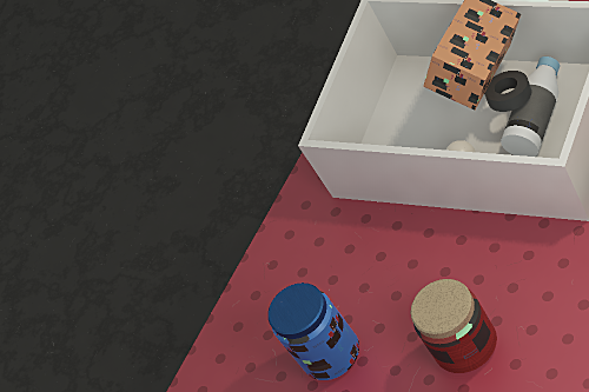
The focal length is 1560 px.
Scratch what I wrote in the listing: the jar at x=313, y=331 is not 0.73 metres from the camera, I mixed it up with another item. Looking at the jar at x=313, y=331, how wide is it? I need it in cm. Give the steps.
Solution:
Distance: about 193.1 cm
Edge pixels: (288, 350), (339, 312)
Size in the image = sqrt((339 - 288)^2 + (350 - 312)^2) = 64 px
Actual size = distance * size in the image / focal length = 193.1 * 64 / 1560 = 7.9 cm
